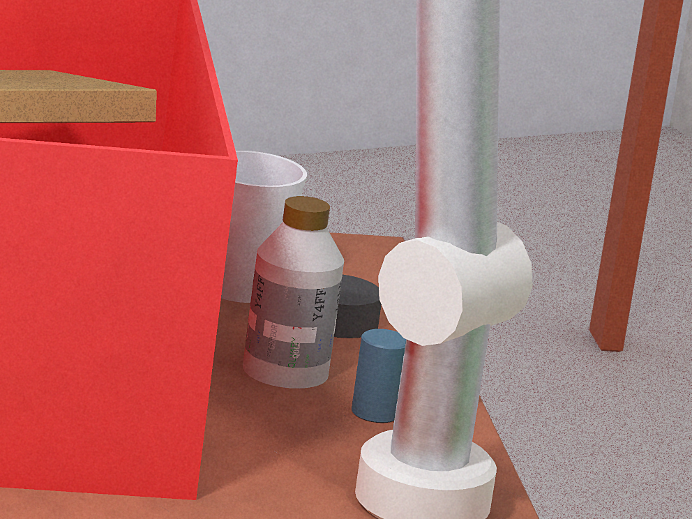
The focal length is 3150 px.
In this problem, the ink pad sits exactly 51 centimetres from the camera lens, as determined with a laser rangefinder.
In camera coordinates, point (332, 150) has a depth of 519 centimetres.
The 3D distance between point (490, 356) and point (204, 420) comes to 256 centimetres.
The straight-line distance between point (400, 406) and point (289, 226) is 21 centimetres.
